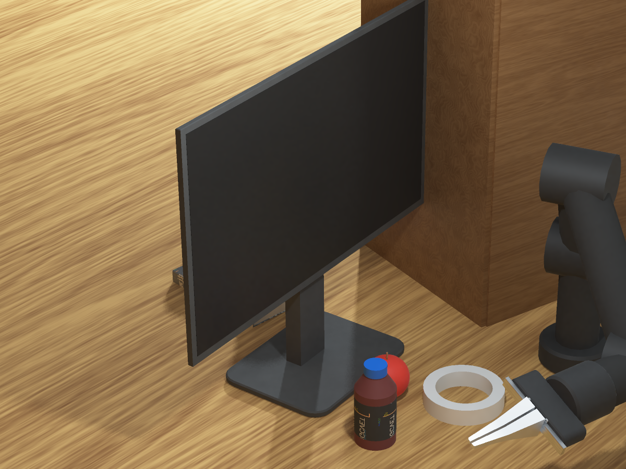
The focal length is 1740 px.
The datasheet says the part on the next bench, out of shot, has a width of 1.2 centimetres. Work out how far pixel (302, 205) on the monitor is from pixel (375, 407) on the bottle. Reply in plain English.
That's roughly 28 centimetres.
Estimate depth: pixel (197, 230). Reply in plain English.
It's about 208 centimetres away.
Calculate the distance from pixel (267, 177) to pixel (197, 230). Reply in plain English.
Around 14 centimetres.
